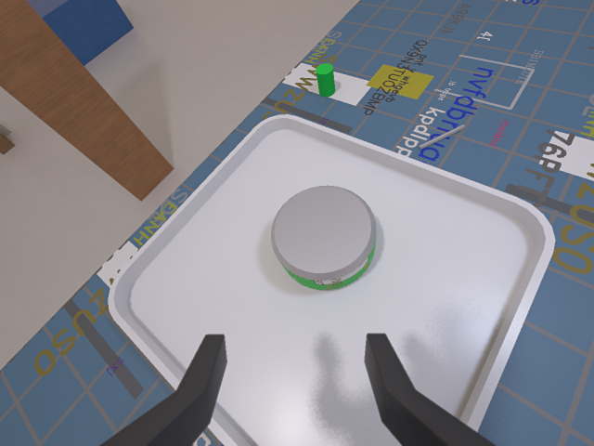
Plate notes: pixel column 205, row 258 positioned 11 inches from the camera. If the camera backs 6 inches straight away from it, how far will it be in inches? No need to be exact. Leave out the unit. 17
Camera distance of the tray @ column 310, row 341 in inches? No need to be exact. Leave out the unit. 9
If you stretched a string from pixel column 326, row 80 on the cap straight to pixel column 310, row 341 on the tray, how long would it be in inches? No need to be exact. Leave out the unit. 11
